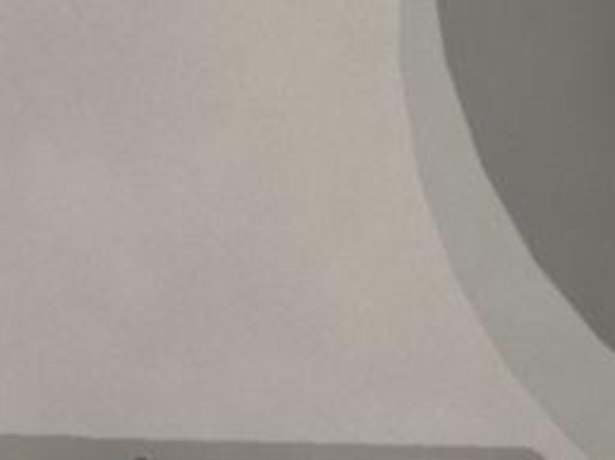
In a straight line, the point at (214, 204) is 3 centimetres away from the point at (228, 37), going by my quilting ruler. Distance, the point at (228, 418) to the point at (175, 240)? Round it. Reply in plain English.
Straight line: 4 centimetres.
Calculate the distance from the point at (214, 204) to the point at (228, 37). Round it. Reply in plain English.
I get 3 centimetres.
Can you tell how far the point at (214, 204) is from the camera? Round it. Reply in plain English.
15 centimetres from the camera.
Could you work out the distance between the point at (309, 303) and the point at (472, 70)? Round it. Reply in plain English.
5 centimetres
